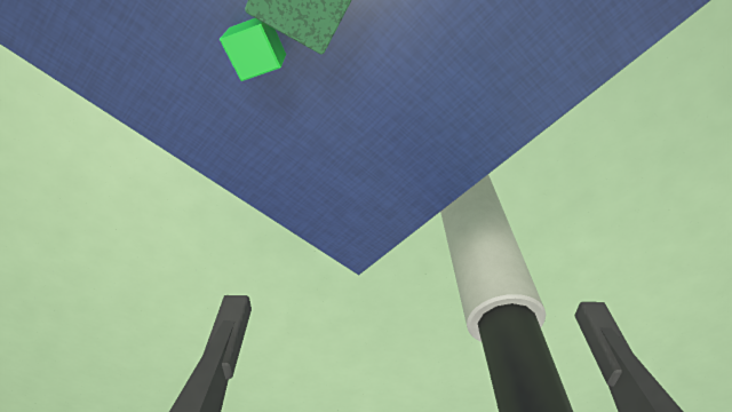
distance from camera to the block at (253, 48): 31.5 centimetres
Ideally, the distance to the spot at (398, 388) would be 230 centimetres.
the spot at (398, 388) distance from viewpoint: 212 centimetres
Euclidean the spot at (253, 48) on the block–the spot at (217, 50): 4.9 centimetres
